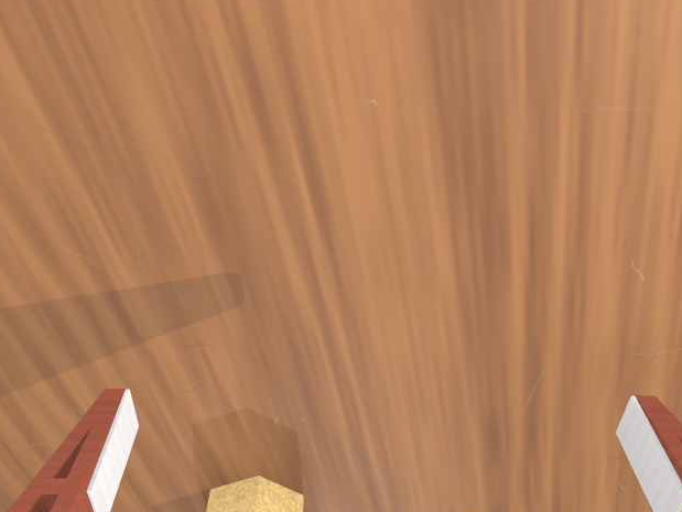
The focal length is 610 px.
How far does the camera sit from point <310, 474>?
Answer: 24.5 cm
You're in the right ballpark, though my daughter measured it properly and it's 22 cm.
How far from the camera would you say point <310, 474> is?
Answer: 22 cm
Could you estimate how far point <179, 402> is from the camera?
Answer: 19.9 cm
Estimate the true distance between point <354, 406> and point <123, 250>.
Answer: 8.9 cm
